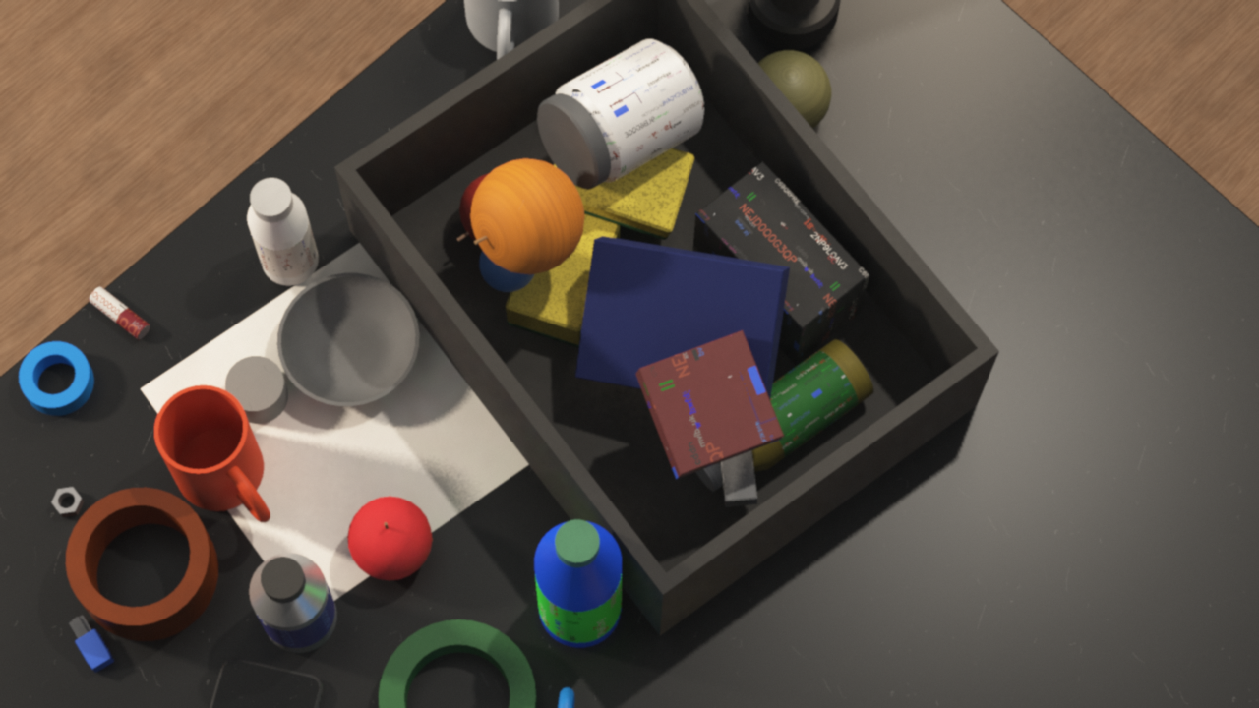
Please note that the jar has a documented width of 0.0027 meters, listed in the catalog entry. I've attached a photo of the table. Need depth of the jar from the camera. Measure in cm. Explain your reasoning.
0.0027 meters can't be right, so I'll go by the picture.
Actual size ≈ 7.8 cm
Edges: (594, 68), (648, 161)
Size in the image = √((648 - 594)² + (161 - 68)²) = 108 px
Focal length ≈ 2600 px
Depth = focal length · actual size / size in the image = 2600 · 7.8 / 108 = 187.8 cm
